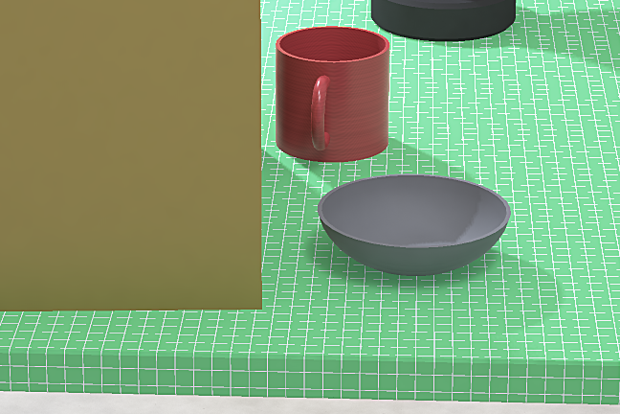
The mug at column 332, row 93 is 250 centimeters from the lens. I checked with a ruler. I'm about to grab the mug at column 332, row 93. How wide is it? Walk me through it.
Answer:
Depth ≈ 250.0 cm (as stated)
Endpoints: (276, 94), (388, 94)
Apparent span = 388 − 276 = 112 px
Focal length ≈ 2510 px
Real span = depth × apparent span / focal length = 250.0 × 112 / 2510 = 11.2 cm
